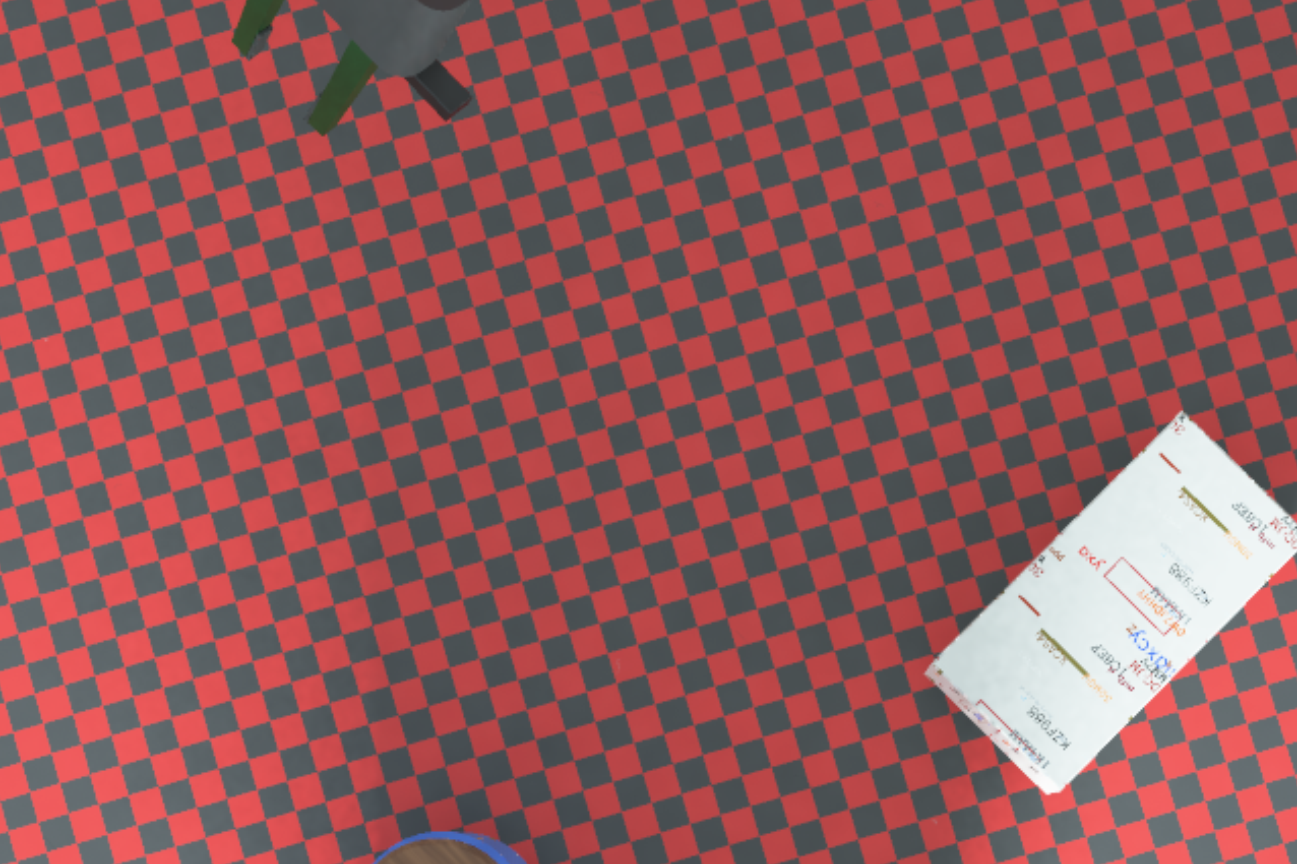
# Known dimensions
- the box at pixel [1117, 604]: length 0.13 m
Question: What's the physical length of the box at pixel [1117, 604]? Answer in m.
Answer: 0.13 m.

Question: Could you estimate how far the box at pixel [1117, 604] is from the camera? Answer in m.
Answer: 1.29 m.

